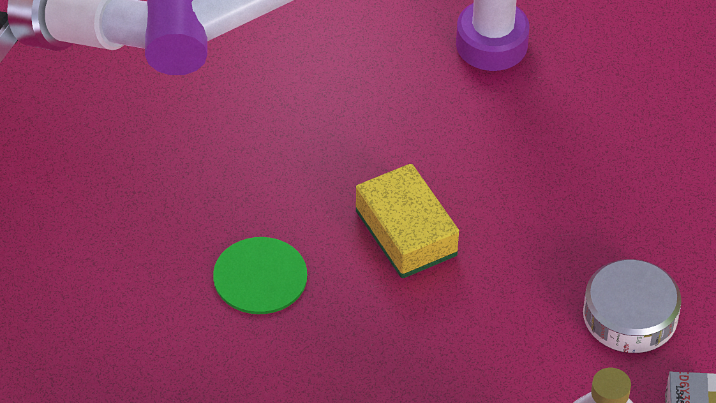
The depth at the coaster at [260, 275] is 2.18 meters.
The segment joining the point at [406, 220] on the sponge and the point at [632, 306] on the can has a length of 0.22 meters.
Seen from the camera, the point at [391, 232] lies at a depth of 2.17 meters.
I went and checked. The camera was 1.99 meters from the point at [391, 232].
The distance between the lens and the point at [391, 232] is 1.99 meters.
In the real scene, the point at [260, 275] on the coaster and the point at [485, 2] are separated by 0.32 meters, point to point.
